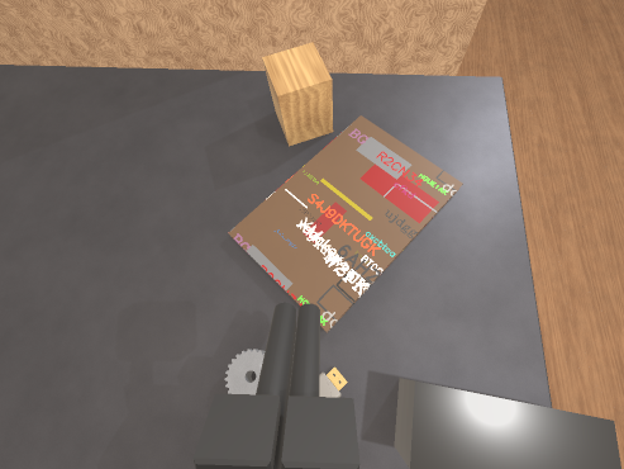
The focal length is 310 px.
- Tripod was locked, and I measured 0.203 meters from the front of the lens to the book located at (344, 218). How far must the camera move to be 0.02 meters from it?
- Going by the figure you gave, it's 0.183 meters.
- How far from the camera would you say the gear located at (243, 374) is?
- 0.166 meters.
